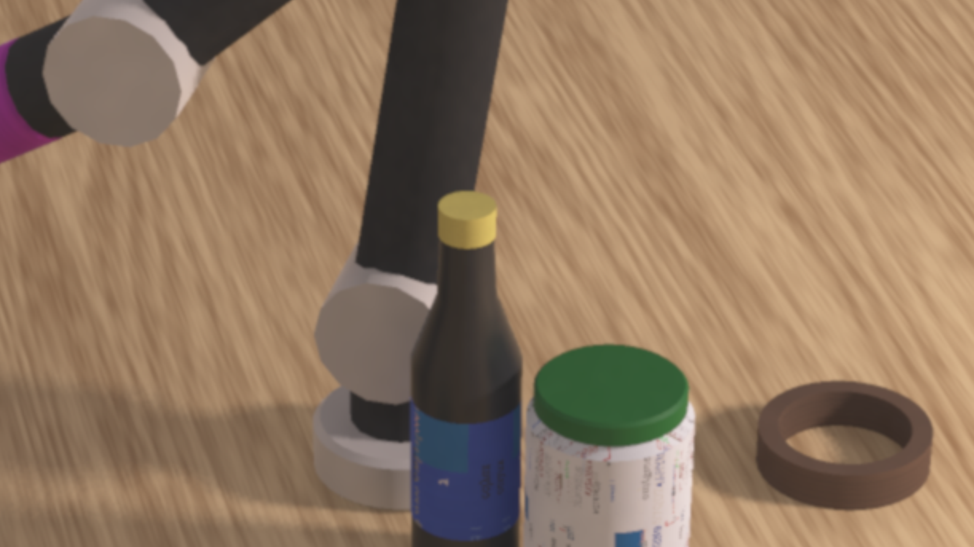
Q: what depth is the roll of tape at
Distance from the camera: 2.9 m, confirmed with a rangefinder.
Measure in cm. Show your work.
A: Distance from the camera ≈ 290.0 cm (from the question)
There's nothing to calculate: the depth is 290.0 cm.
